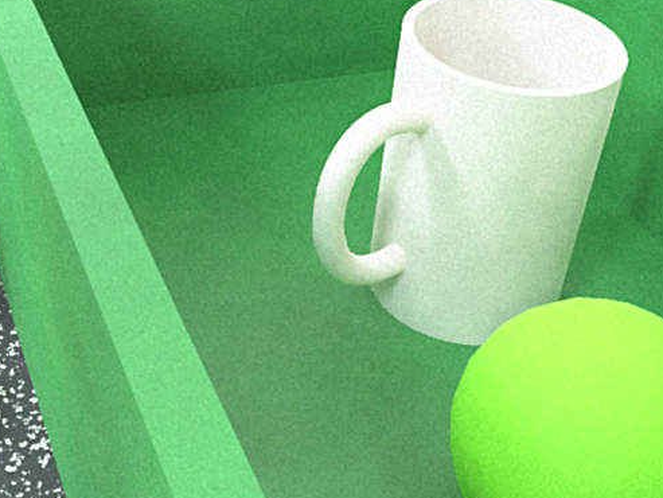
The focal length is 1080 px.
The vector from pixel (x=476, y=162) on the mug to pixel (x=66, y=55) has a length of 0.206 m.
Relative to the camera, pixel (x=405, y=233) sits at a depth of 0.359 m.
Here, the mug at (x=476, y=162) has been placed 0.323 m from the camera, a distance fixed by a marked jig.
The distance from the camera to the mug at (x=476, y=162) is 0.323 m.
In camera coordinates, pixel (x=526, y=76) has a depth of 0.375 m.
